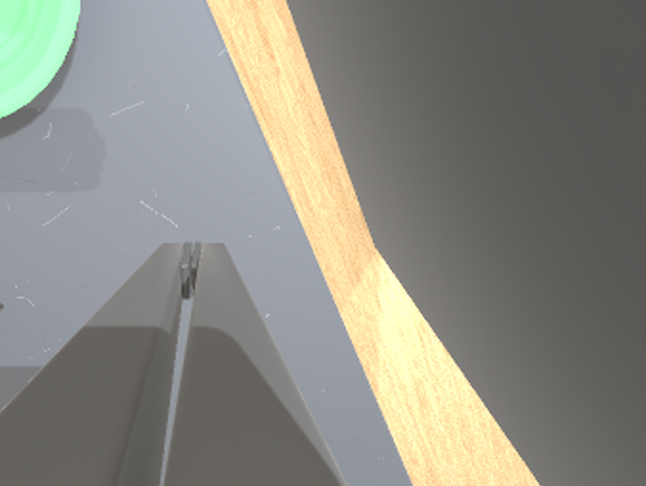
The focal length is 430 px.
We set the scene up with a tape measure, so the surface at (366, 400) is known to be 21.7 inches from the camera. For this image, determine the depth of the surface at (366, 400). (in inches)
Using the given value, 21.7 inches.

